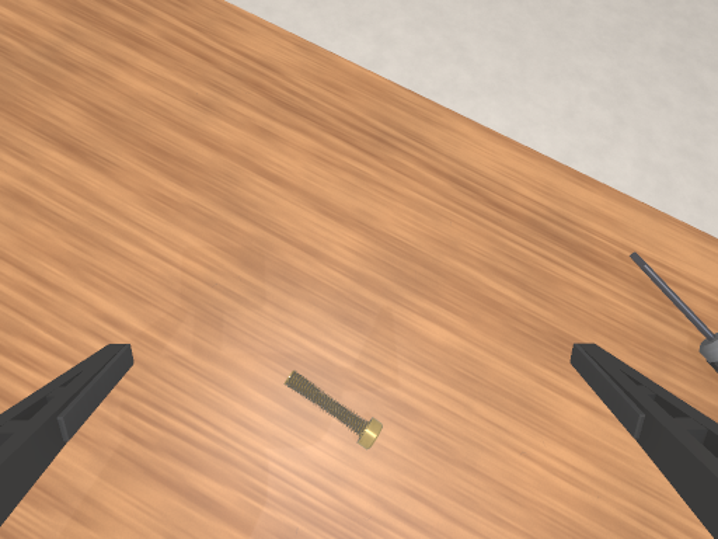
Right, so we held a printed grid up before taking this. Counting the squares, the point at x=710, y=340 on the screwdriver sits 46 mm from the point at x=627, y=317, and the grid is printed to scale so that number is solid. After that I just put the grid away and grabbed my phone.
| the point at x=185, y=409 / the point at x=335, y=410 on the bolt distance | 80 mm |
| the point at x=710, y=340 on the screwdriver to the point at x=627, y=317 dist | 46 mm |
